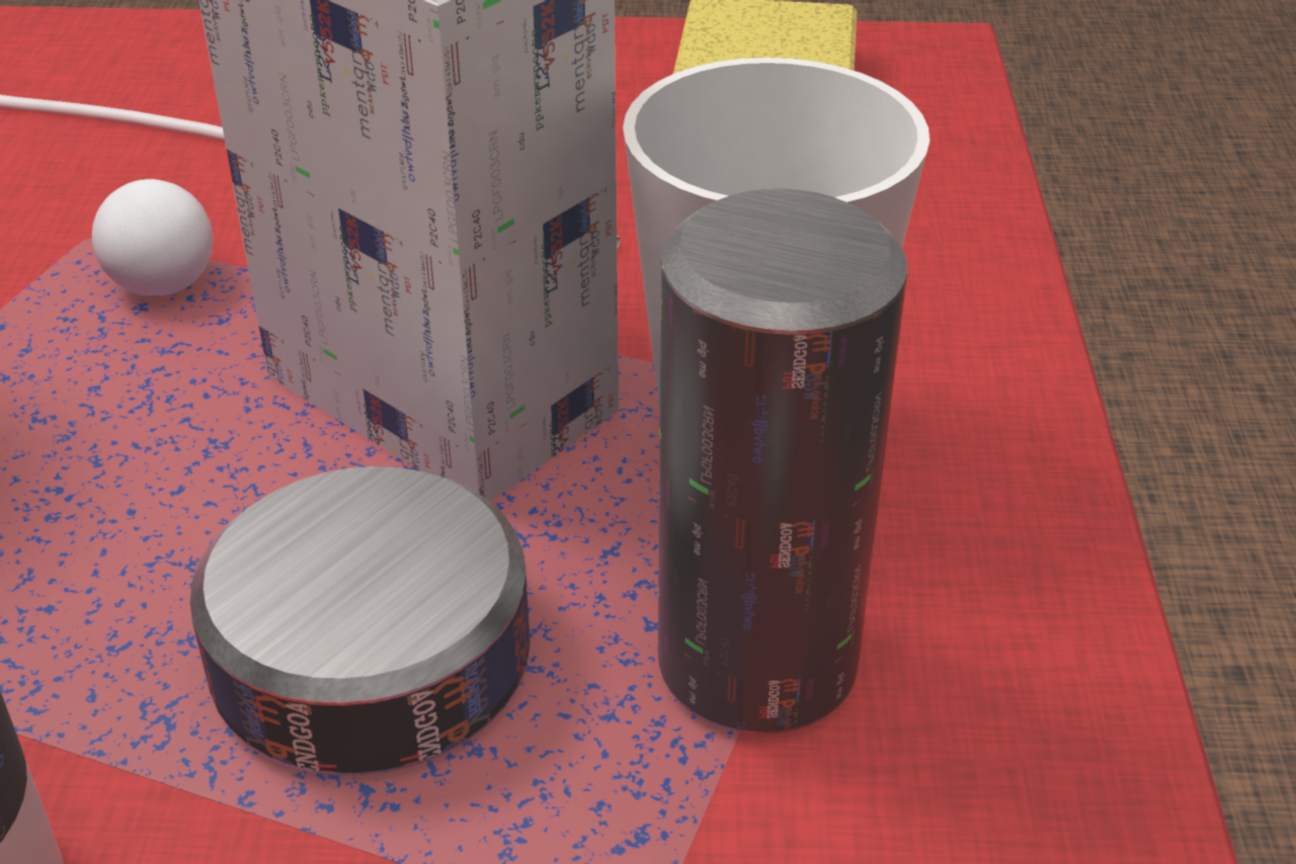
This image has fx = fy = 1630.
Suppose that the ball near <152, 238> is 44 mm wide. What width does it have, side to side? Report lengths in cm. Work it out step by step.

Actual size ≈ 4.4 cm (given)
There's nothing to calculate: the width is 4.4 cm.
